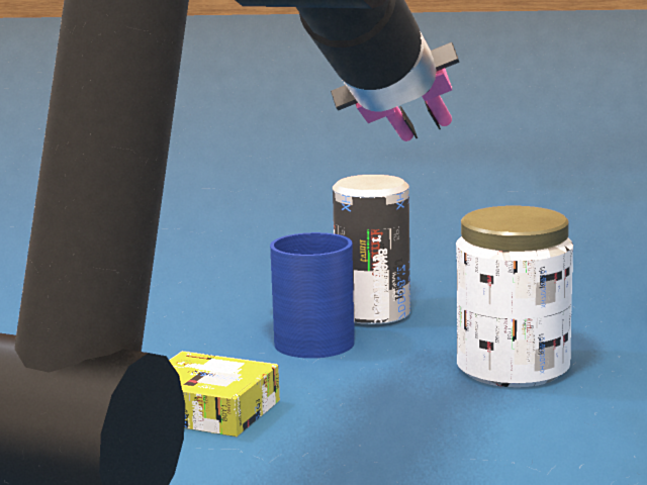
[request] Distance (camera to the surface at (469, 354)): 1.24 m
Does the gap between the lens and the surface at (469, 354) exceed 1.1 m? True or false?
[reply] true
